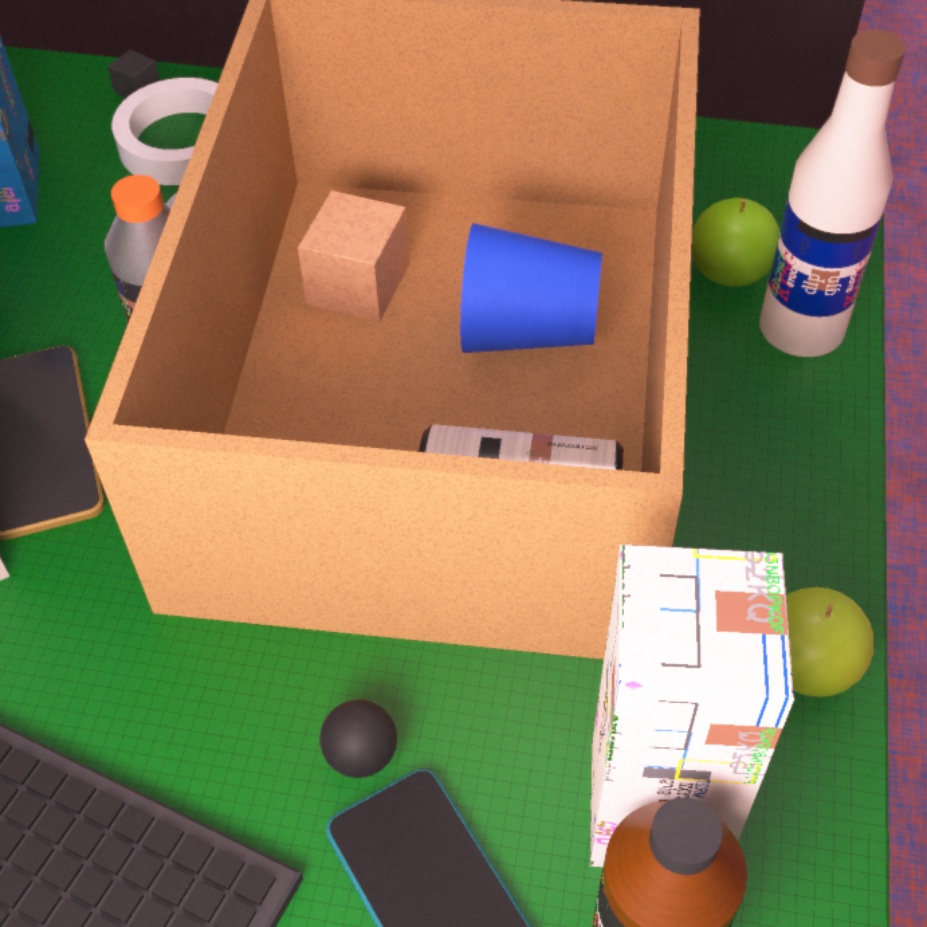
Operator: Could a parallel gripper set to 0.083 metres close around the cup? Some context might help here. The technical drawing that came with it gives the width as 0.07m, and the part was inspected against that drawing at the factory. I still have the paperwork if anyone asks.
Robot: Yes.
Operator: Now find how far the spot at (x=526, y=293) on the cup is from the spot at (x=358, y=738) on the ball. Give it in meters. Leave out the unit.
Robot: 0.253
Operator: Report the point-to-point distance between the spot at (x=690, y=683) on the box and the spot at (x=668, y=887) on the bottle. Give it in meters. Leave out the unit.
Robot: 0.079
